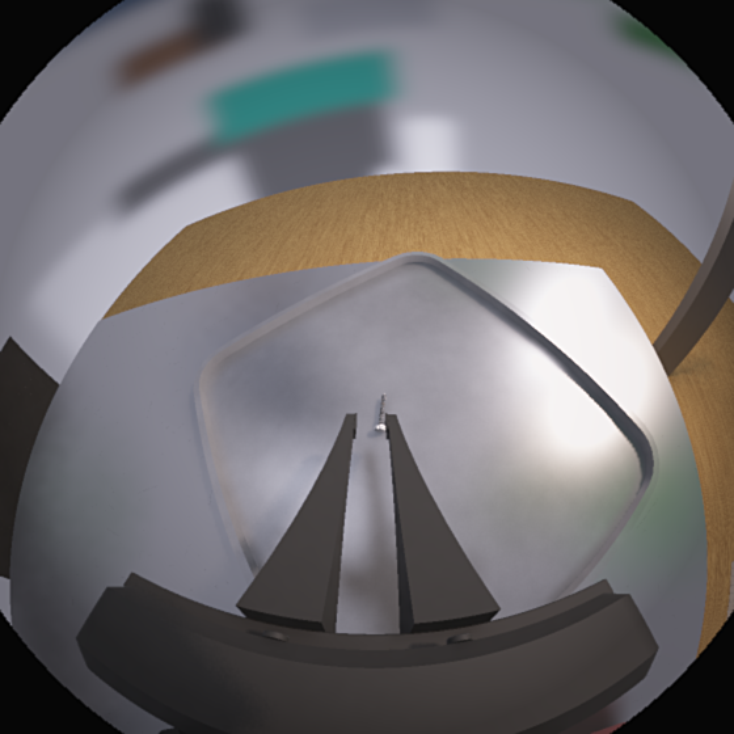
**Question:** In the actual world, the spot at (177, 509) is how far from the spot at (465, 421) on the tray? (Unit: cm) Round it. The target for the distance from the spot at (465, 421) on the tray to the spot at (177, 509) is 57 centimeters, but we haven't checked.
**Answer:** 22 centimeters

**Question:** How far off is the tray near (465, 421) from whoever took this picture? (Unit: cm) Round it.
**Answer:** 17 centimeters

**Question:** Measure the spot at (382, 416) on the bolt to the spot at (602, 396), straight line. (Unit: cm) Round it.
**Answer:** 17 centimeters

